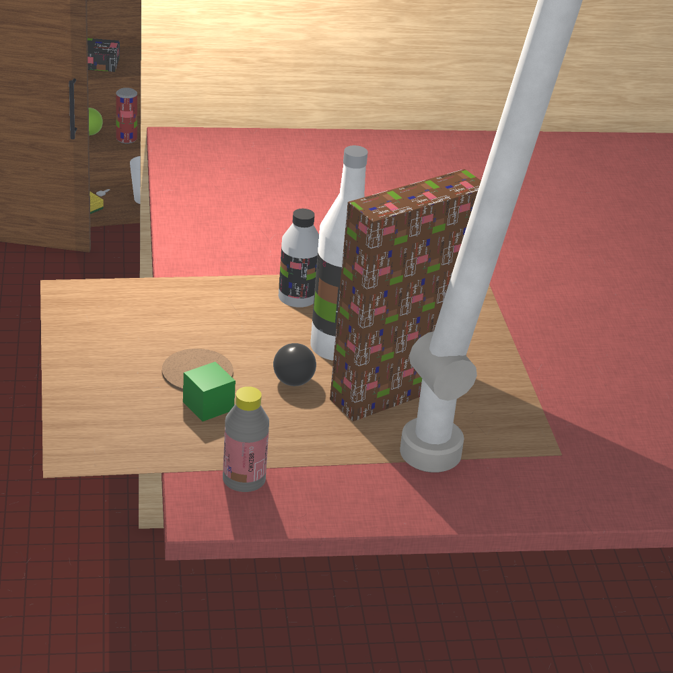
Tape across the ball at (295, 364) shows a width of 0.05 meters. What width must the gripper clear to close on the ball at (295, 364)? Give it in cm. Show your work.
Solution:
Physical span = 5.0 cm (given)
So the width is 5.0 cm.
